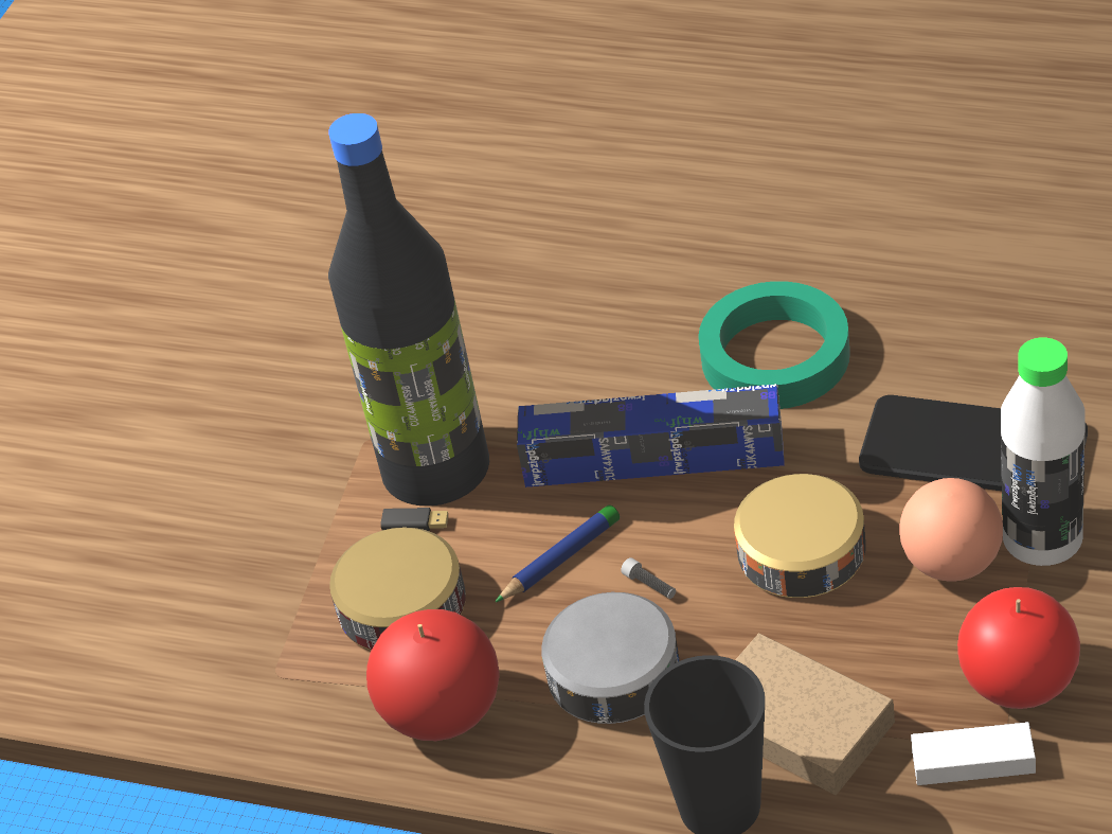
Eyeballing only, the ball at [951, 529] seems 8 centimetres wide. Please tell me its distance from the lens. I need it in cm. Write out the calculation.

Real span ≈ 6.5 cm
Edge pixels: (899, 529), (1002, 529)
Span in pixels = 1002 - 899 = 103 px
Focal length ≈ 2580 px
Depth = focal length · real span / span in pixels = 2580 · 6.5 / 103 = 162.8 cm
